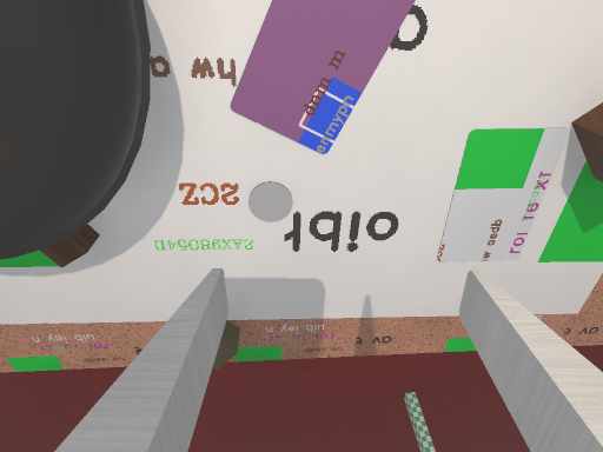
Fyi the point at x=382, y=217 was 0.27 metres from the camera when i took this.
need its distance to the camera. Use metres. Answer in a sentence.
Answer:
The camera is 0.27 metres from the point at x=382, y=217.
